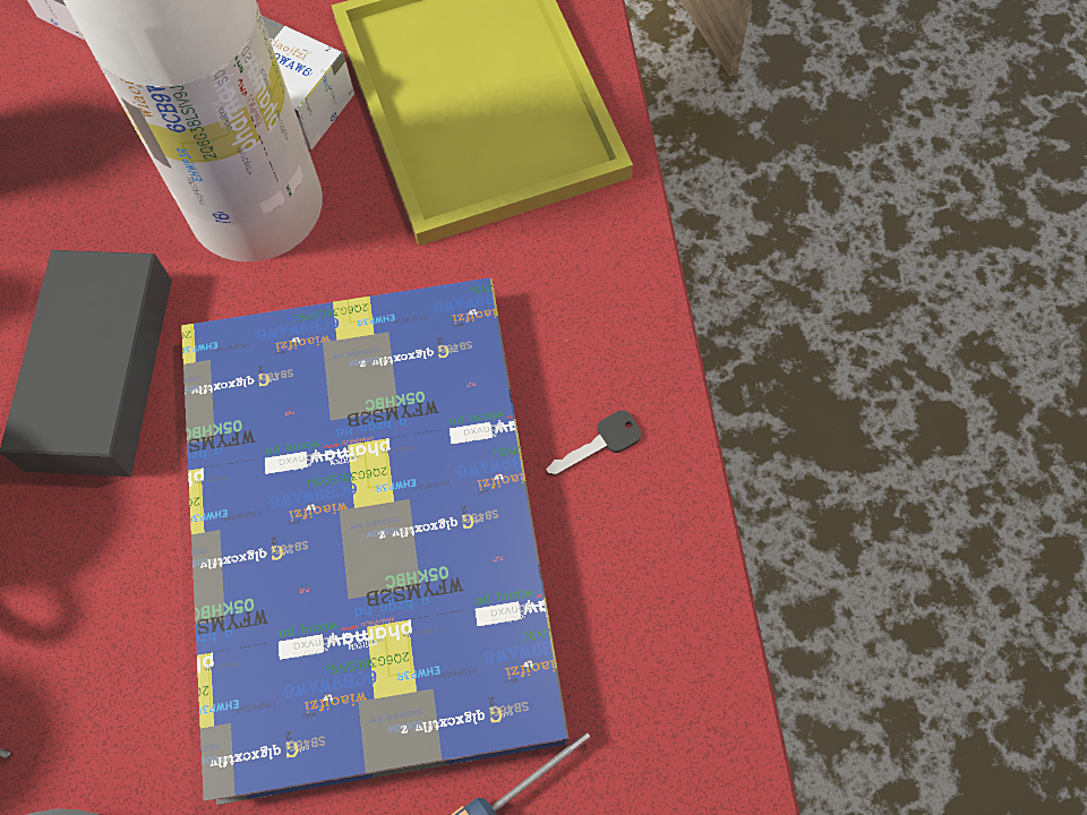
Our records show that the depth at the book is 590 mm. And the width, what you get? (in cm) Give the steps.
Depth = 59.0 cm (given)
Opposite edges: (192, 566), (530, 510)
Size in the image = sqrt((530 - 192)**2 + (566 - 510)**2) = 343 px
Focal length ~ 1170 px
Real size = depth * size in the image / focal length = 59.0 * 343 / 1170 = 17.3 cm
